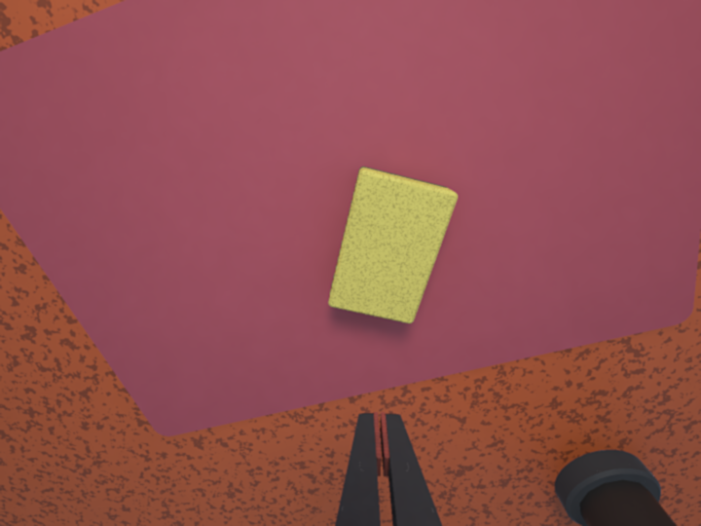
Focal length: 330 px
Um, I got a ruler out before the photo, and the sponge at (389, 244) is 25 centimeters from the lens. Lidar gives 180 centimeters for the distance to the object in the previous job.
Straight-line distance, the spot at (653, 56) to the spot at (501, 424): 35 centimeters.
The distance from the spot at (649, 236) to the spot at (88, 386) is 55 centimeters.
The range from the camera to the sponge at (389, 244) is 25 centimeters.
